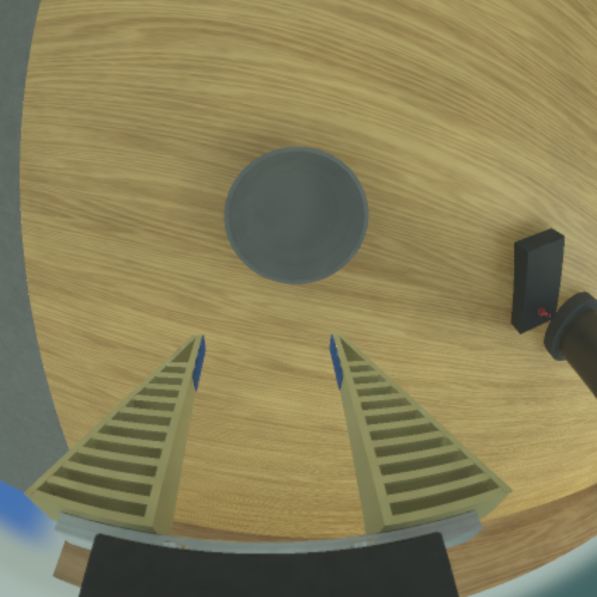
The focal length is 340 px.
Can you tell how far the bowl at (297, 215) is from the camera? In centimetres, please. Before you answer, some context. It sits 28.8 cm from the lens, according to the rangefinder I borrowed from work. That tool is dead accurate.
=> 28.8 centimetres
